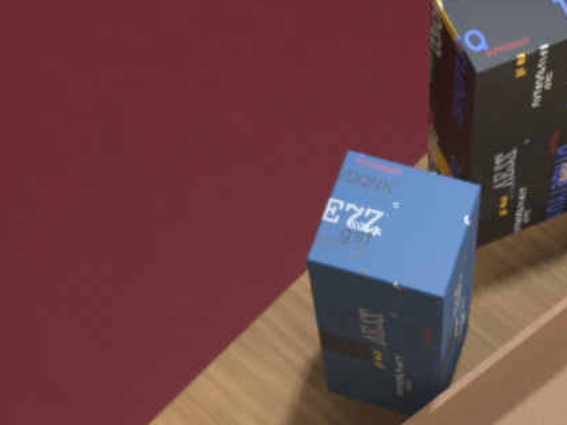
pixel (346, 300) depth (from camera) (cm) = 74.3
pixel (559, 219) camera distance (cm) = 93.2
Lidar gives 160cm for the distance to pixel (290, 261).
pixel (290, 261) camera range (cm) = 160
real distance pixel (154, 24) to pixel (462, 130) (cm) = 103.2
